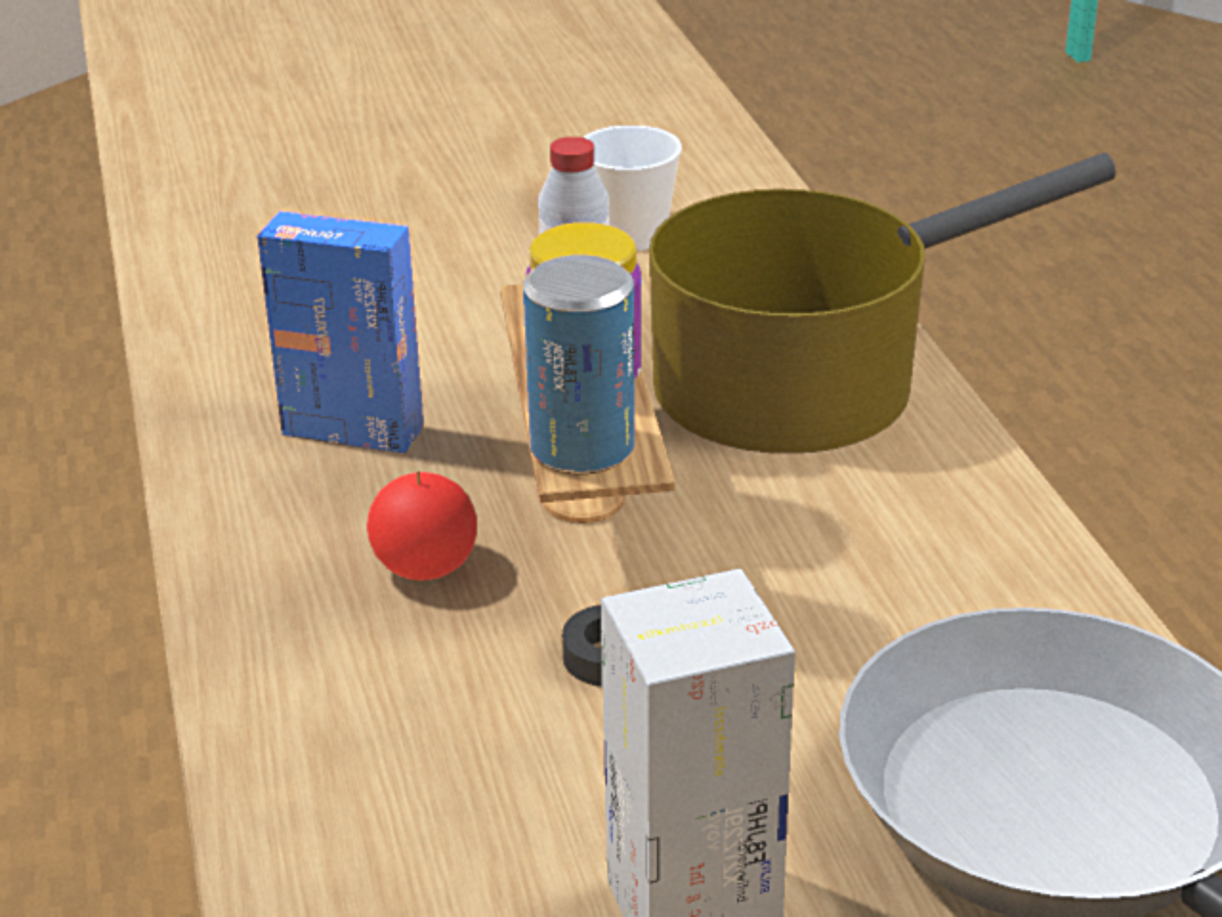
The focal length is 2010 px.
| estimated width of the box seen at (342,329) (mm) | 105 |
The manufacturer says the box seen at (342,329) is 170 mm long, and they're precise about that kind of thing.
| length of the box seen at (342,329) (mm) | 170 |
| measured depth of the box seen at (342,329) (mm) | 1422 |
